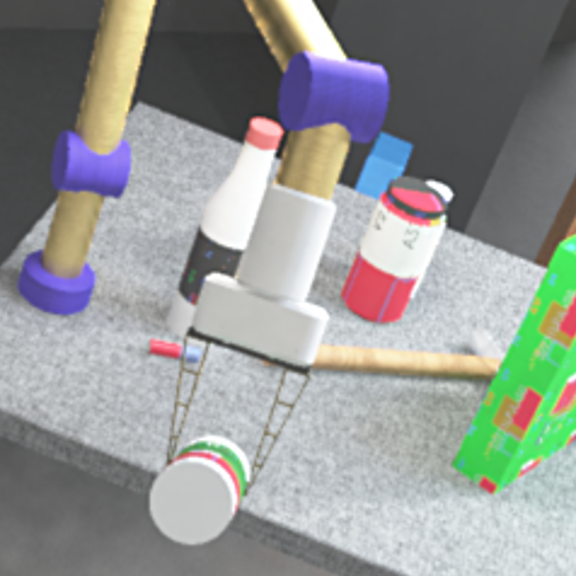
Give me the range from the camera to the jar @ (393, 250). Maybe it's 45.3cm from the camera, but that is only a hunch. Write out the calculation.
True size ≈ 15.8 cm
Edges: (364, 318), (423, 183)
Size in pixels = √((423 − 364)² + (318 − 183)²) = 147 px
Focal length ≈ 1630 px
Distance = focal length × true size ÷ size in pixels = 1630 × 15.8 ÷ 147 = 175.2 cm
